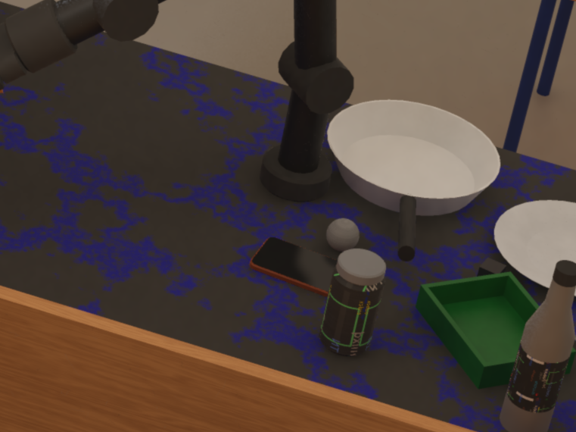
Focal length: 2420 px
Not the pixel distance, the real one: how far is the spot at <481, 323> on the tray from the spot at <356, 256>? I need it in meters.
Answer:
0.2 metres
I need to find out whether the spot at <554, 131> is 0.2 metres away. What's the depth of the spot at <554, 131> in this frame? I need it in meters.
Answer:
4.9 metres
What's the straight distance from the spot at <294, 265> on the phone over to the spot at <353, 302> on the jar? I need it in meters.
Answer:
0.2 metres
